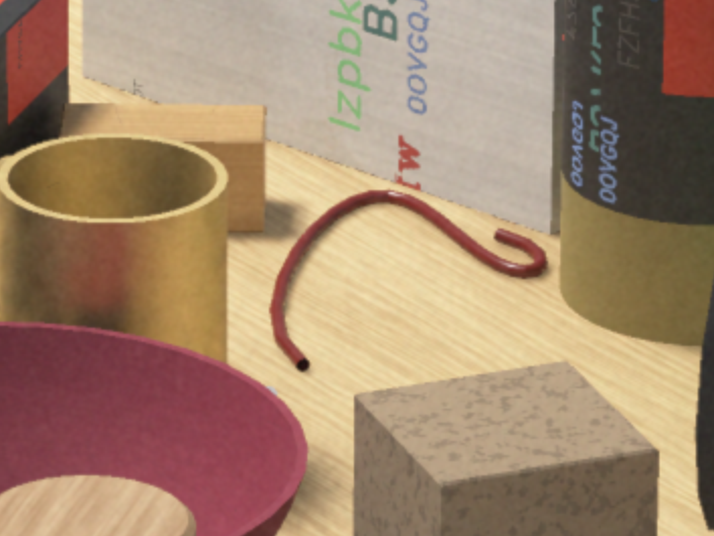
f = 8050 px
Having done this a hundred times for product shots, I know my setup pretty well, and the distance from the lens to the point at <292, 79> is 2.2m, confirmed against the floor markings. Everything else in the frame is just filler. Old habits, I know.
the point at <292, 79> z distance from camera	2.2m
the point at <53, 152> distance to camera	2.02m
